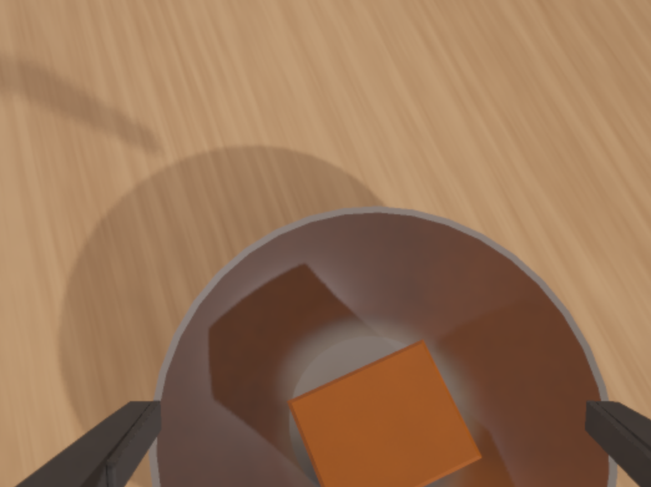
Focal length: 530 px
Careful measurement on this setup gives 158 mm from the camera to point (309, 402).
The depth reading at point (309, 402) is 158 mm.
